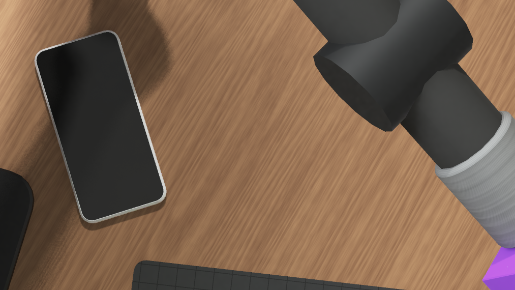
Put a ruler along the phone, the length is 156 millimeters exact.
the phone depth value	892 millimeters
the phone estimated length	156 millimeters
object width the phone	76 millimeters
